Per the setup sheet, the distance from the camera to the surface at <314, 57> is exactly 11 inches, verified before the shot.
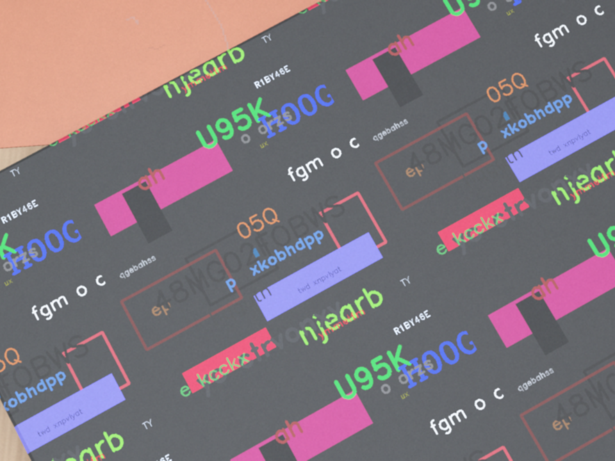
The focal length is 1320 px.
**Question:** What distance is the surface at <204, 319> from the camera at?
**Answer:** That's 10.6 inches.

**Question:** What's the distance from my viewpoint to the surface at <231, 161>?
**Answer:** 10.9 inches from the camera.

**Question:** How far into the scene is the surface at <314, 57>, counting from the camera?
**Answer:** That's 11 inches.

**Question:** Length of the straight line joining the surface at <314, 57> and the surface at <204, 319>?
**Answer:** Straight line: 2.4 inches.

